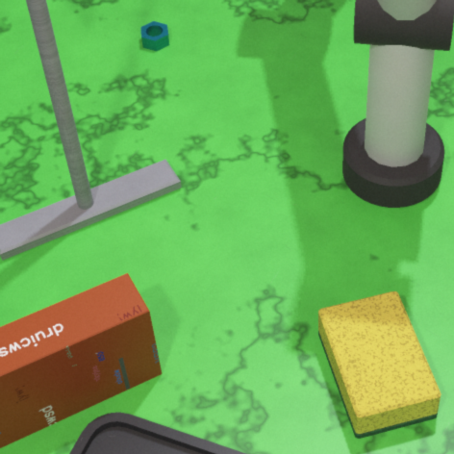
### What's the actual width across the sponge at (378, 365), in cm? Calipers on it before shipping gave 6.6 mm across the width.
6.6 mm can't be right. It looks like about 6.6 centimetres.

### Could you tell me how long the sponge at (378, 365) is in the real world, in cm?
10 centimetres.

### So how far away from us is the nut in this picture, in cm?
106 centimetres.

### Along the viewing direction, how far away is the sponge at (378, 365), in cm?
78 centimetres.

